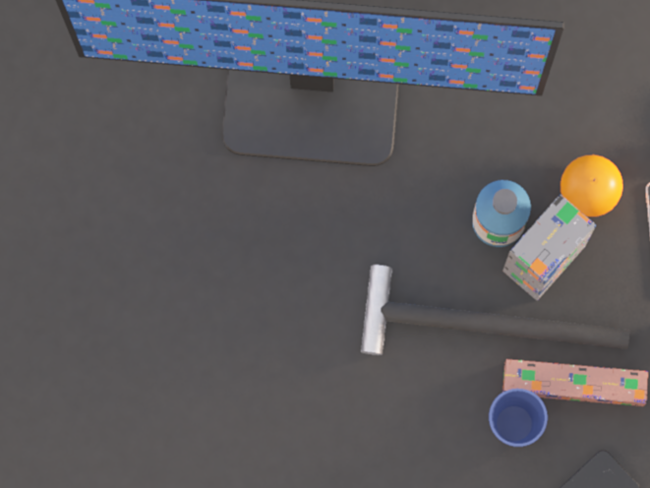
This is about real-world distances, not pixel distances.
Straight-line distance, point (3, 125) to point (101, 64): 0.15 meters.
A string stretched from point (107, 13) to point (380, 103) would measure 0.49 meters.
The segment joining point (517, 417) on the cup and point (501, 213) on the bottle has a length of 0.27 meters.
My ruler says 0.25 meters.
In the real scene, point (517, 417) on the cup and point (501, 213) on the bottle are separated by 0.25 meters, point to point.
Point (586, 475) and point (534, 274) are 0.26 meters apart.
